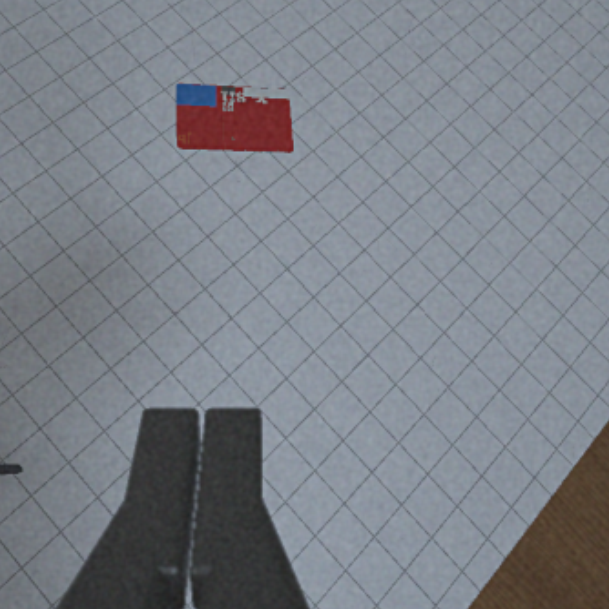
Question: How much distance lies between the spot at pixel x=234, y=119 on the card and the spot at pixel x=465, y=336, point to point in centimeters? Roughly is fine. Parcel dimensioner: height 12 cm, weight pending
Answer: 23 cm

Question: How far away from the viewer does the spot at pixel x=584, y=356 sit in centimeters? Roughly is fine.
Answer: 49 cm

